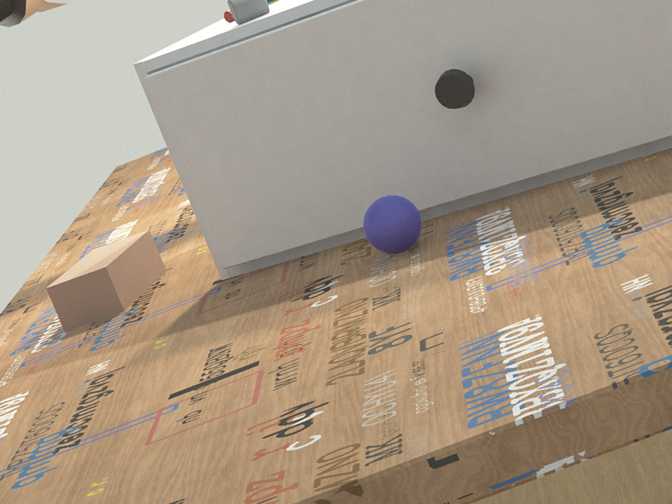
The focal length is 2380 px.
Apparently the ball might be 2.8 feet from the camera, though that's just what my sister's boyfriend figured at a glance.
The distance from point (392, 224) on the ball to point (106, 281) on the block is 1.1 feet.
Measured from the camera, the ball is 5.2 feet away.
